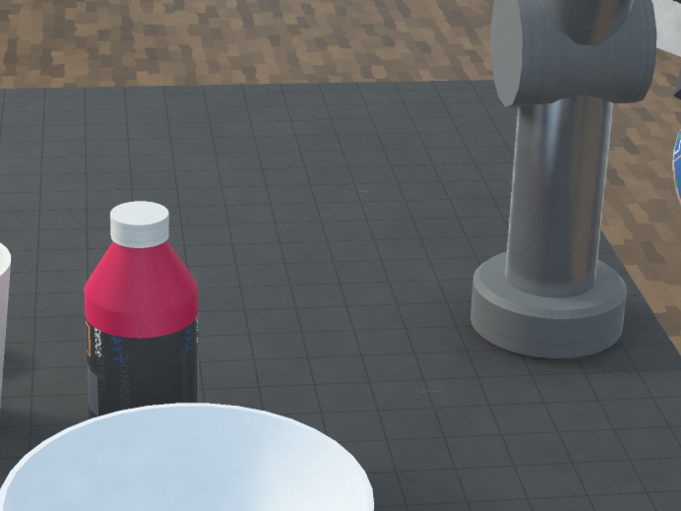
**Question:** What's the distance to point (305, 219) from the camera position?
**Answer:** About 49.6 inches

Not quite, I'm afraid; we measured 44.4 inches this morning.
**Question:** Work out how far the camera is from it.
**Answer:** 44.4 inches

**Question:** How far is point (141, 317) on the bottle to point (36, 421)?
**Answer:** About 4.5 inches

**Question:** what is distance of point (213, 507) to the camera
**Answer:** About 31.7 inches

